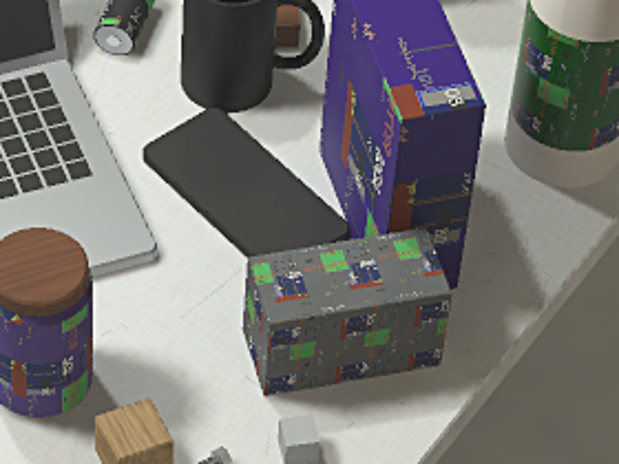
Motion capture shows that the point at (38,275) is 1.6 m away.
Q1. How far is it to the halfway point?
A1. 0.8 m.

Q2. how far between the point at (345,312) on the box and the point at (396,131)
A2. 0.11 m.

